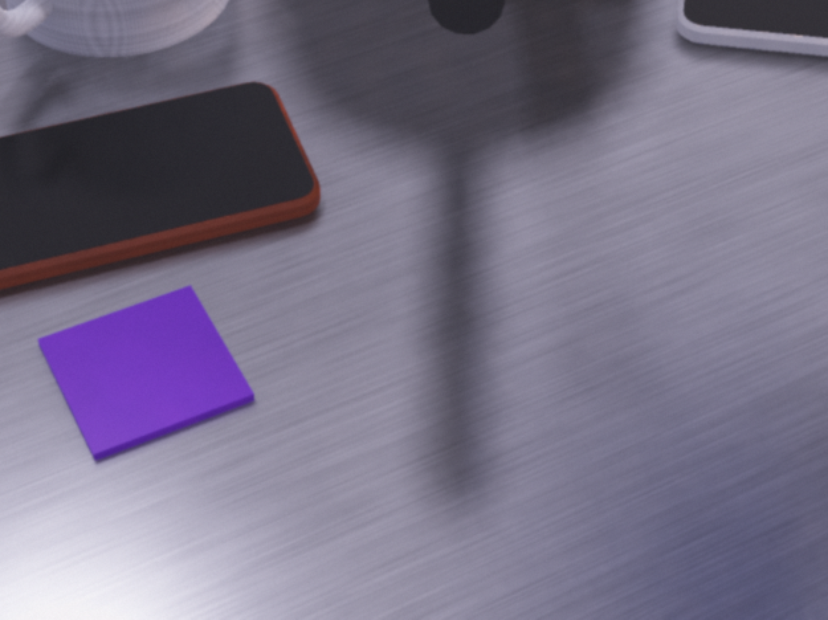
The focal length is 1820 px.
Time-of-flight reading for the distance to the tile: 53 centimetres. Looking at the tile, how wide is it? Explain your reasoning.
Depth = 53.0 cm (your figure)
Edge pixels: (65, 400), (222, 340)
Size in pixels = sqrt((222 - 65)^2 + (400 - 340)^2) = 168 px
Actual size = depth * size in pixels / focal length = 53.0 * 168 / 1820 = 4.9 cm
